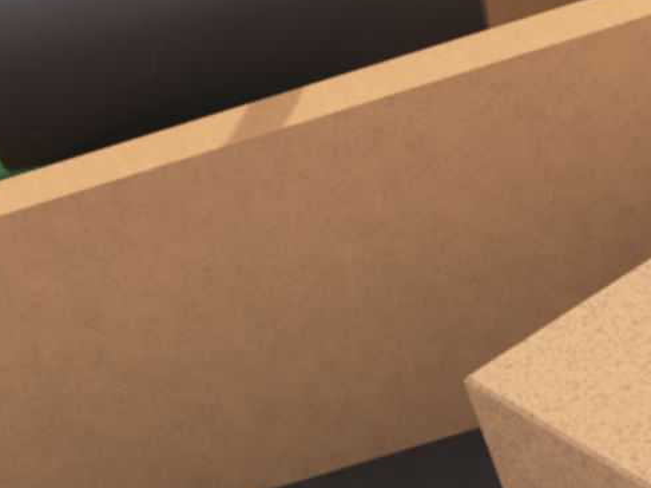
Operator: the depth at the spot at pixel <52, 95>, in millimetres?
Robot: It's roughly 925 mm from the lens.
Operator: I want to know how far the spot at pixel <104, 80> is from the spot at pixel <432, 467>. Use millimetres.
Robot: Straight line: 101 mm.
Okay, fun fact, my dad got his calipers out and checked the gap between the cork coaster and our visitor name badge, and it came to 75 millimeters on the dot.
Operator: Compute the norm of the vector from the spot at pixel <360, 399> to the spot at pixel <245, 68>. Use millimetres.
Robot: Around 71 mm.
